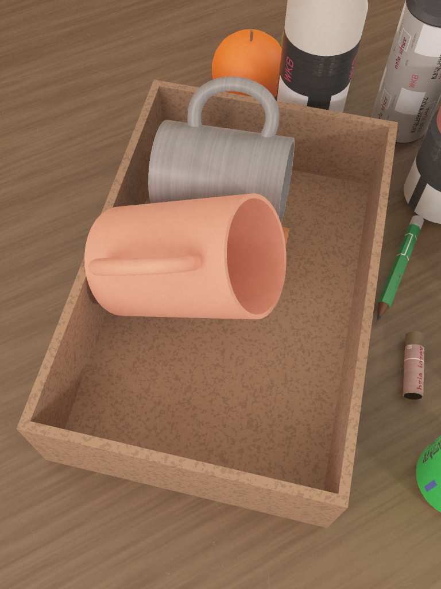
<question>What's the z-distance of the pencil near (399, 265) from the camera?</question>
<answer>0.513 m</answer>
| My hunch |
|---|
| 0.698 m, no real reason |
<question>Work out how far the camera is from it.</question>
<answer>0.513 m</answer>
